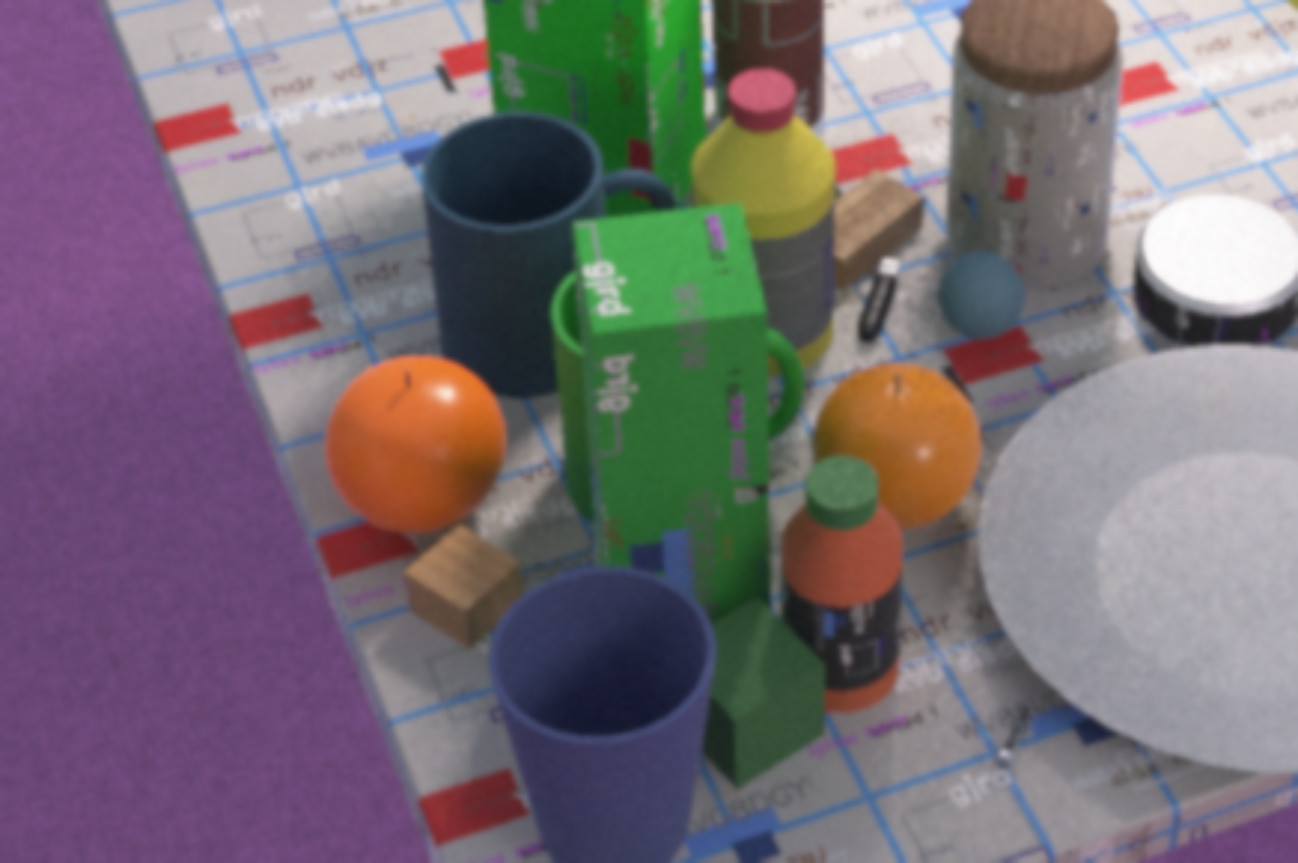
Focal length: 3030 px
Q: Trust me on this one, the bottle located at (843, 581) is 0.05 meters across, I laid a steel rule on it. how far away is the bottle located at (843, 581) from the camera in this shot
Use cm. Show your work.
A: Actual size = 5.0 cm (your figure)
Opposite edges: (781, 584), (900, 584)
Size in the image = 900 - 781 = 119 px
Depth = focal length × actual size / size in the image = 3030 × 5.0 / 119 = 127.3 cm
